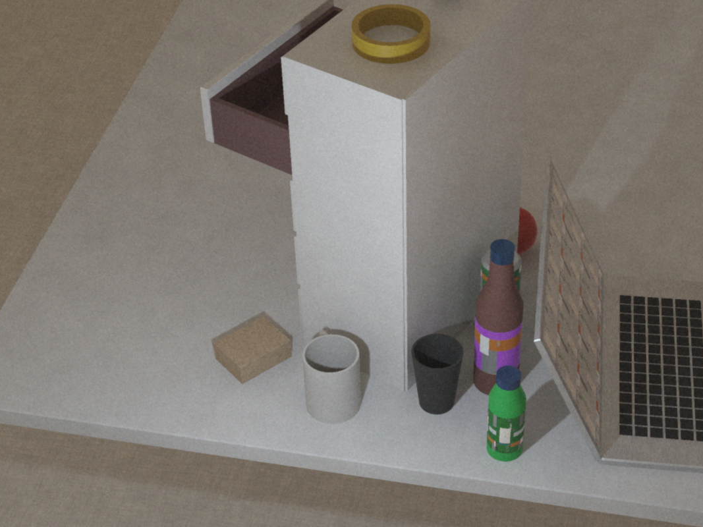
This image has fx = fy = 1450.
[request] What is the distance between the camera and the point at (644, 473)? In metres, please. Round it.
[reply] 1.8
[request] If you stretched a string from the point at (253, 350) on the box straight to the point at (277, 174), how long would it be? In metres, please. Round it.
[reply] 0.4
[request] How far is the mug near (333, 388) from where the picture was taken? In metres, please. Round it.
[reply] 1.8
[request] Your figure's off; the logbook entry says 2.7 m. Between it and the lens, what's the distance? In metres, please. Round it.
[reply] 2.7
